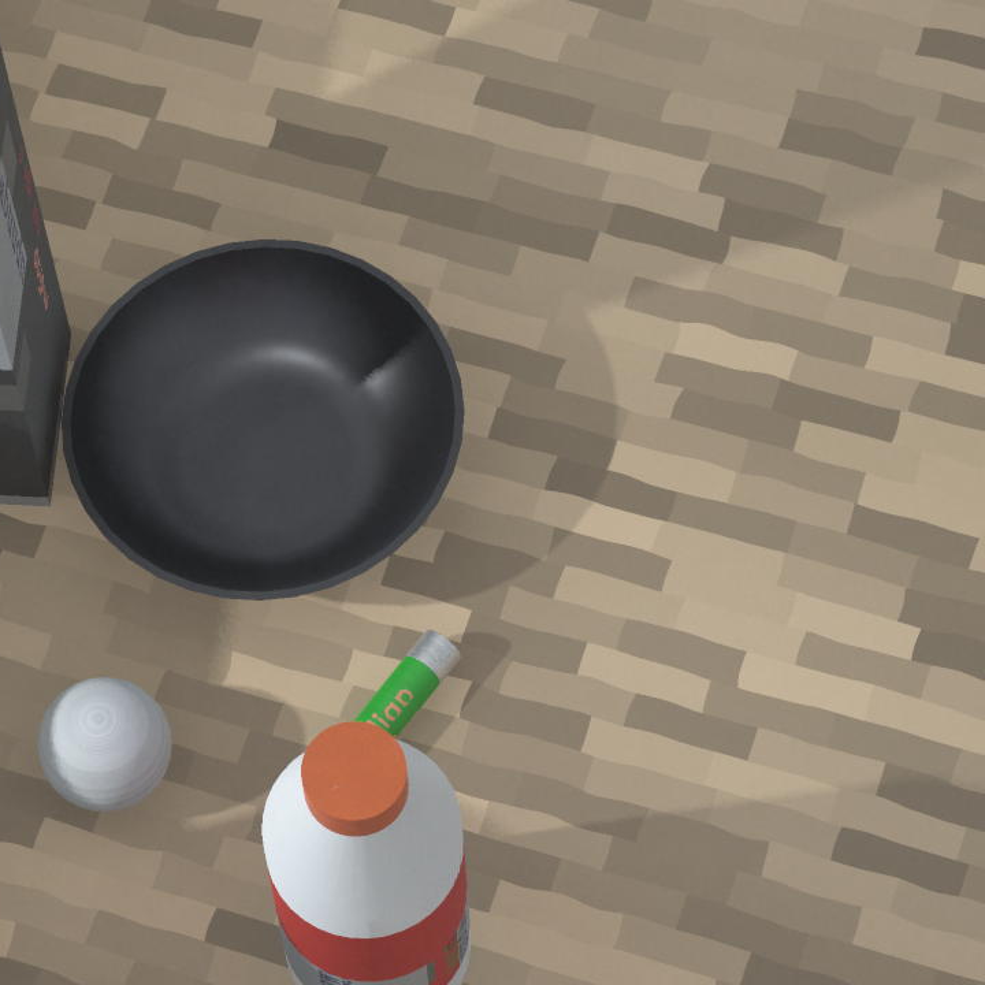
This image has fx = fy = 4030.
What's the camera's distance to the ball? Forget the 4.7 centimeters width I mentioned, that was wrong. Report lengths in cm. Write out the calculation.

Real span ~ 4.2 cm
Endpoints: (57, 697), (151, 791)
Span in pixels = sqrt((151 - 57)**2 + (791 - 697)**2) = 133 px
Distance = focal length * real span / span in pixels = 4030 * 4.2 / 133 = 127.3 cm
